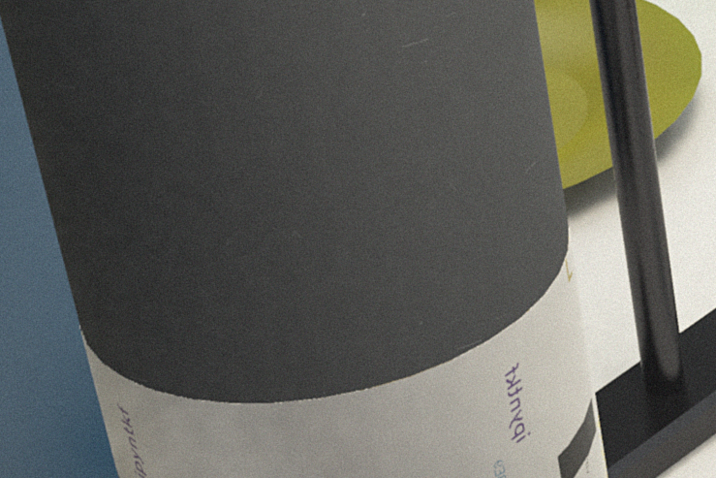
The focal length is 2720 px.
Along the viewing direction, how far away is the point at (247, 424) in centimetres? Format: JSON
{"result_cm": 44.7}
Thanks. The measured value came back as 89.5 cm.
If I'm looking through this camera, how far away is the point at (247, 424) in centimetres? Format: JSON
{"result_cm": 89.5}
